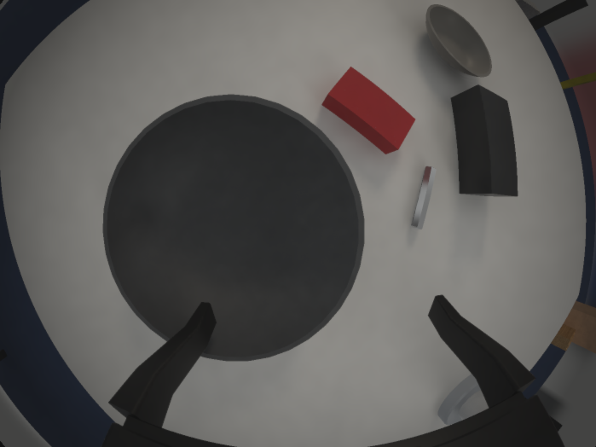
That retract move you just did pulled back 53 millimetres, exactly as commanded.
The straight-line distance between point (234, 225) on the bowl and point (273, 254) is 30 millimetres.
